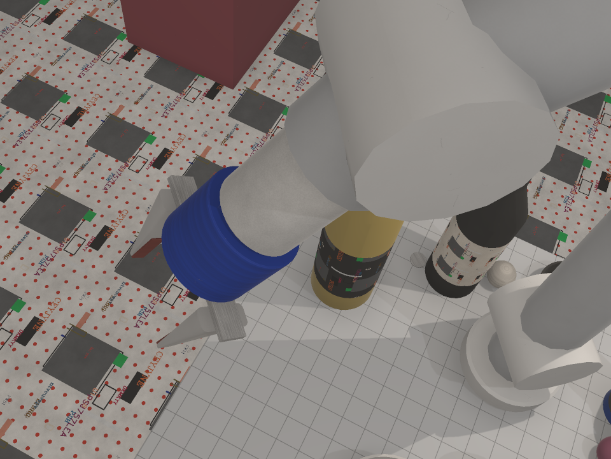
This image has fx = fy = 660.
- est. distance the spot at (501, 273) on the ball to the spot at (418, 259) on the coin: 11.6 centimetres
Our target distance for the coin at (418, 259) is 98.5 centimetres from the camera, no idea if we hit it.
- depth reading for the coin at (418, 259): 94.5 centimetres
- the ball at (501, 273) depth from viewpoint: 90.6 centimetres
